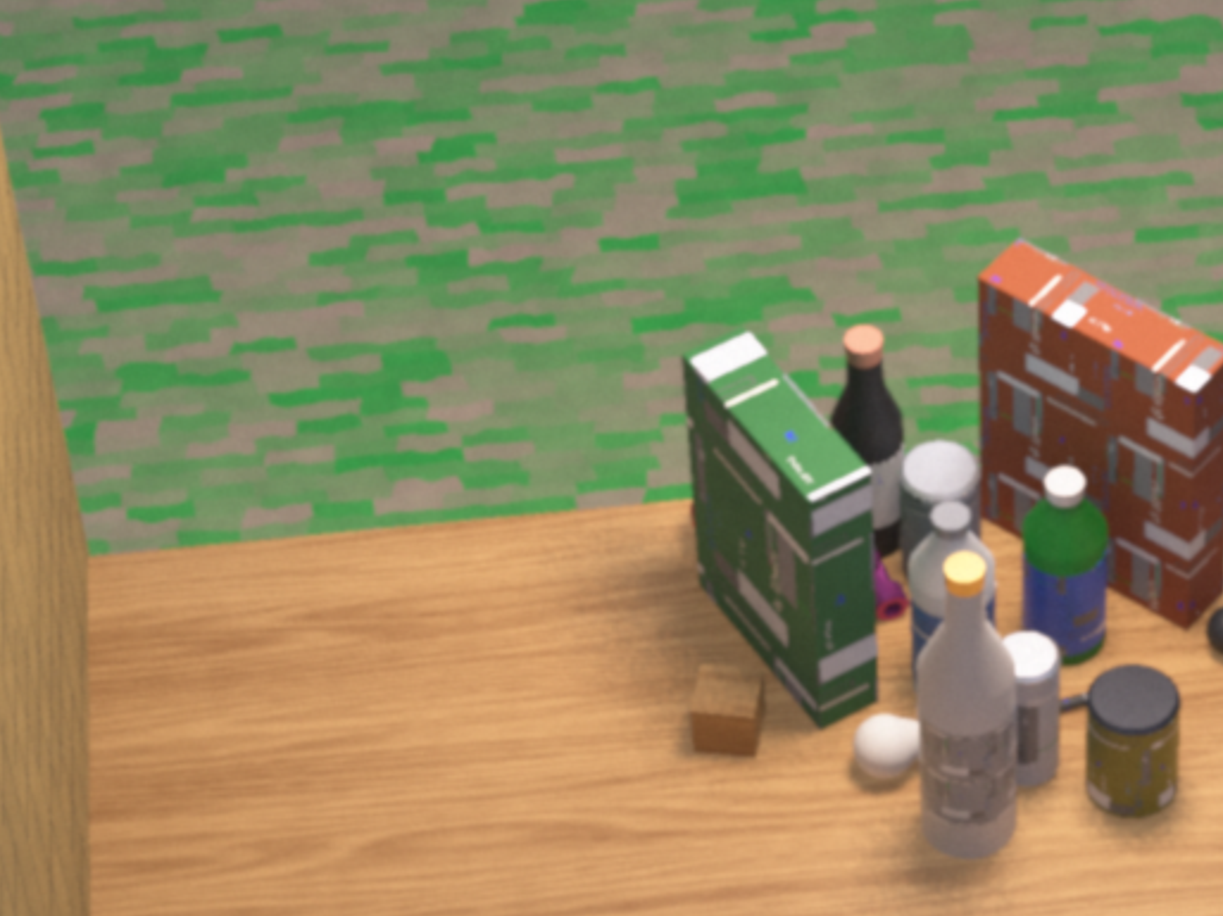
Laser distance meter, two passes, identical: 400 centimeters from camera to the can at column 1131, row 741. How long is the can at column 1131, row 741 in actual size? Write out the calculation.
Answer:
Distance ≈ 400.0 cm (from the question)
Opposite edges: (1132, 664), (1132, 817)
Span in the image = 817 - 664 = 153 px
Focal length ≈ 5060 px
Physical span = distance · span in the image / focal length = 400.0 · 153 / 5060 = 12.1 cm
